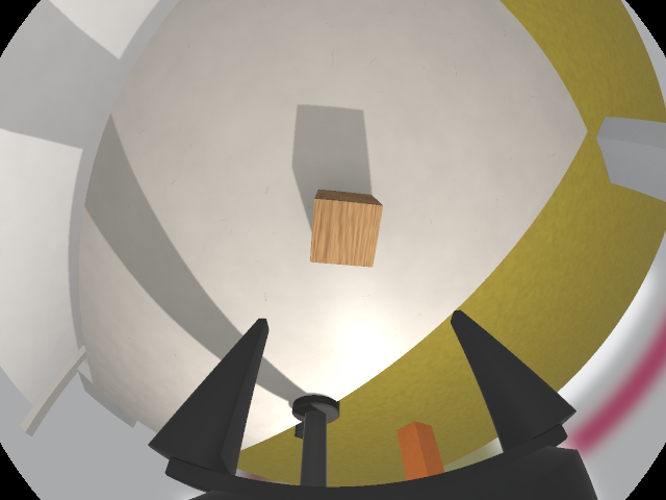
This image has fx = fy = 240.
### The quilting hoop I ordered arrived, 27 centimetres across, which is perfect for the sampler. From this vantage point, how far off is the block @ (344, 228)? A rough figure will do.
20 centimetres

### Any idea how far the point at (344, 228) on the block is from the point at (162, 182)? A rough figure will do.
23 centimetres

